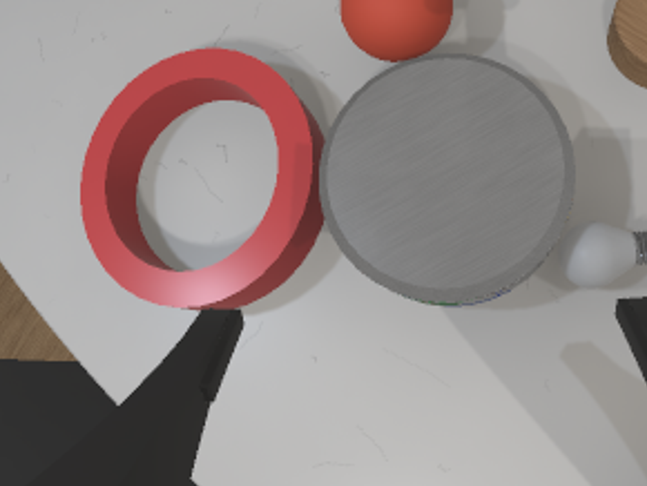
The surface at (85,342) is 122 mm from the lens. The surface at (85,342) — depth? No need to estimate: it's 122 mm.
